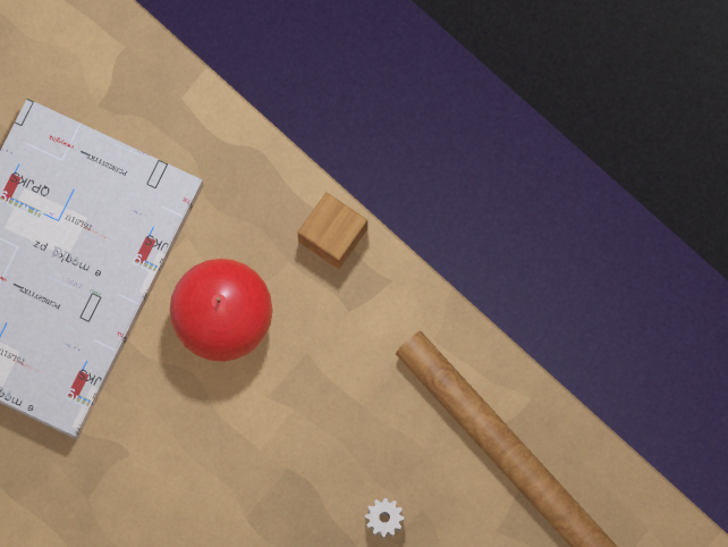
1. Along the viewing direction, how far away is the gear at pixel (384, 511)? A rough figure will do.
Roughly 2.1 m.
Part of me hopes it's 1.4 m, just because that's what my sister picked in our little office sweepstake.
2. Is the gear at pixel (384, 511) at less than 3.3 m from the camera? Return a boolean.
True
